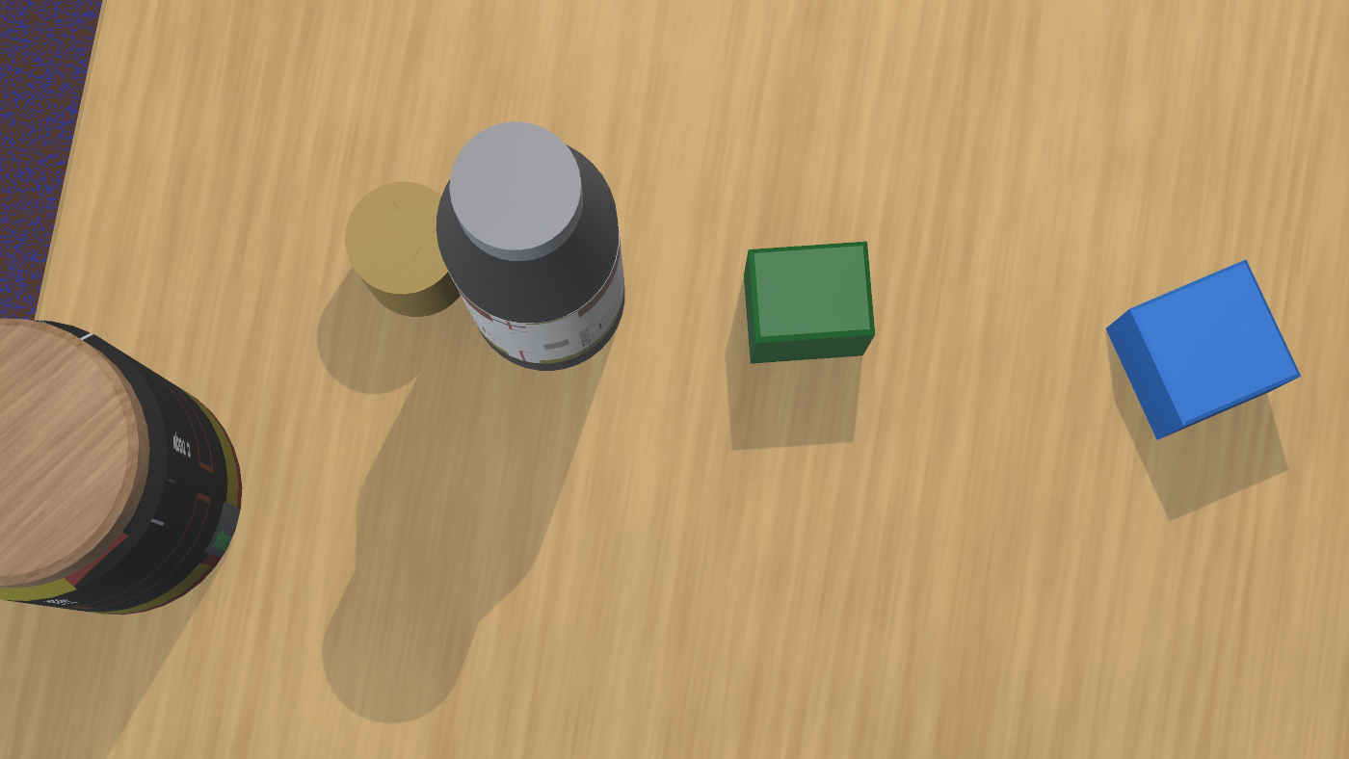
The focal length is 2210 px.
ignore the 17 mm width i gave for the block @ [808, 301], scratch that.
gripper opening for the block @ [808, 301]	34 mm
